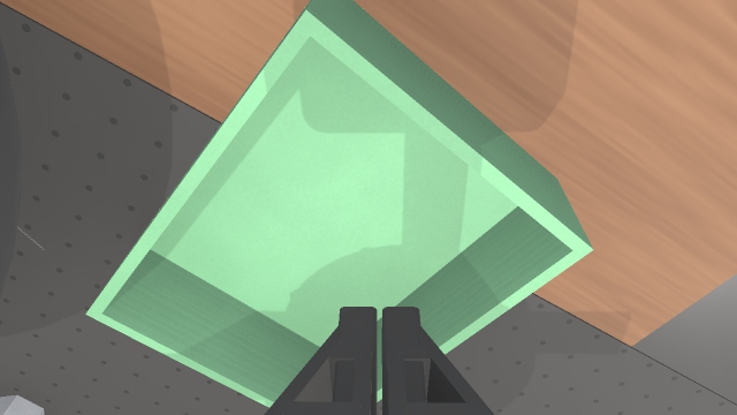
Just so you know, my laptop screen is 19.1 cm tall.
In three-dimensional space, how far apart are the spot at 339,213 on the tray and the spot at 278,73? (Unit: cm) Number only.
5.6
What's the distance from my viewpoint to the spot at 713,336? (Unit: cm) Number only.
101.2
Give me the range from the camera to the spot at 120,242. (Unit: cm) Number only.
15.2
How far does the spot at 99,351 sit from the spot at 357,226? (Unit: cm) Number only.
11
